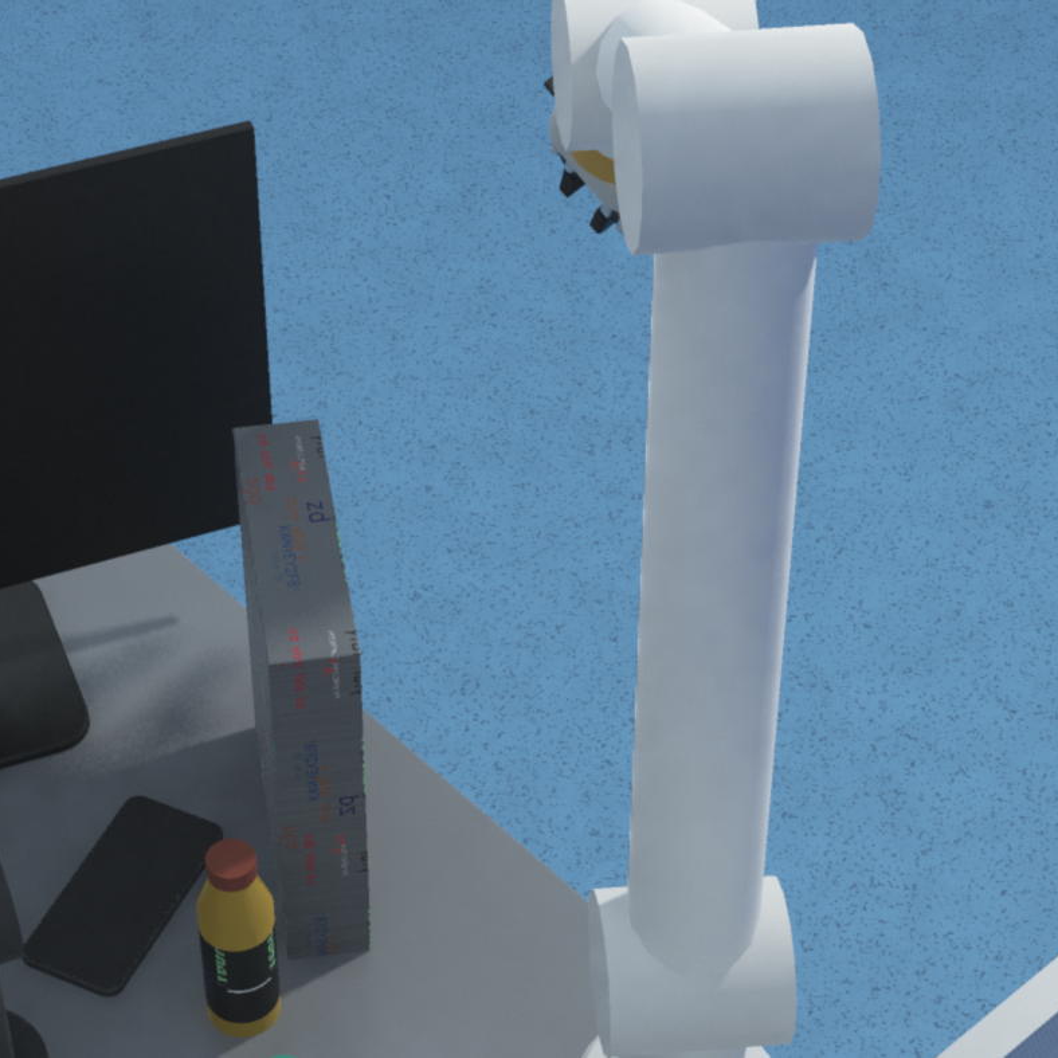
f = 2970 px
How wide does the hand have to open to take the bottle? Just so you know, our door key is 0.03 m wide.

~0.04 m

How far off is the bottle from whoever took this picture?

~1.77 m

